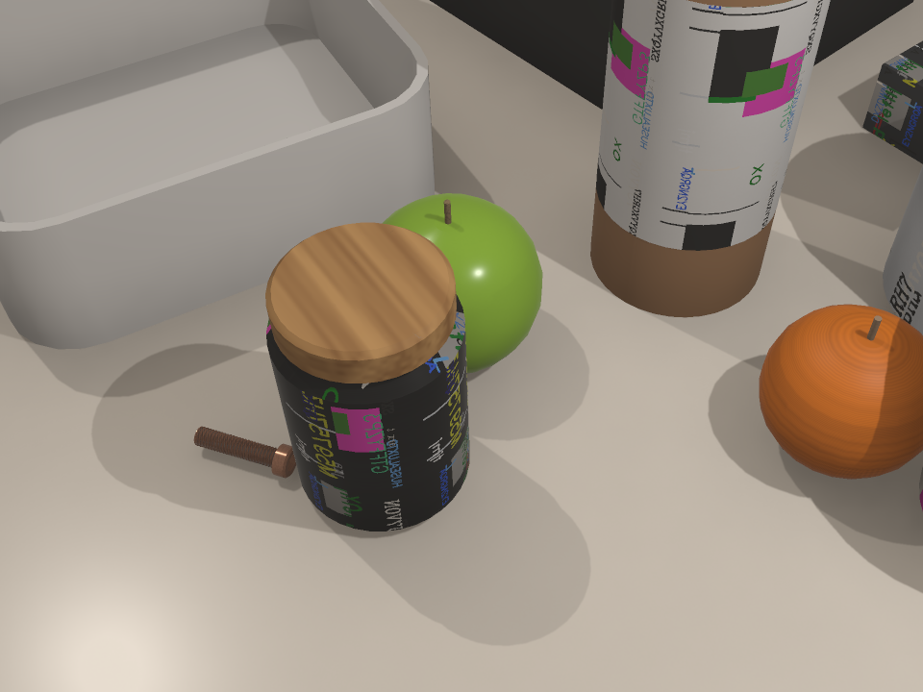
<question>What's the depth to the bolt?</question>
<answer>0.417 m</answer>
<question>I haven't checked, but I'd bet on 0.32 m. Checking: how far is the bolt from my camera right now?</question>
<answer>0.417 m</answer>
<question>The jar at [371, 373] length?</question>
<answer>0.112 m</answer>
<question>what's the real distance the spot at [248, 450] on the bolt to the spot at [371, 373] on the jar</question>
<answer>0.105 m</answer>
